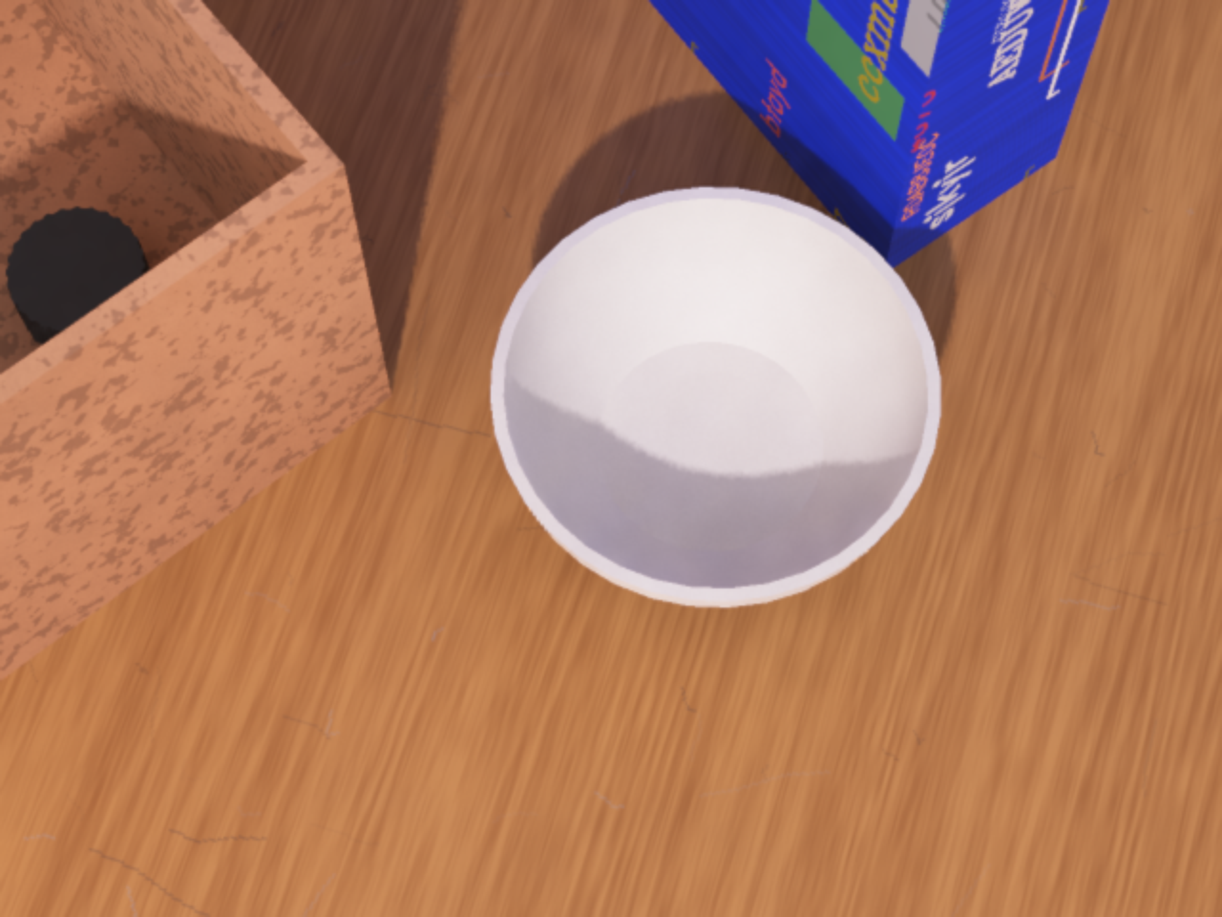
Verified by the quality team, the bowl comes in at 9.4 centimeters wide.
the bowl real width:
9.4 centimeters
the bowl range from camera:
56.2 centimeters
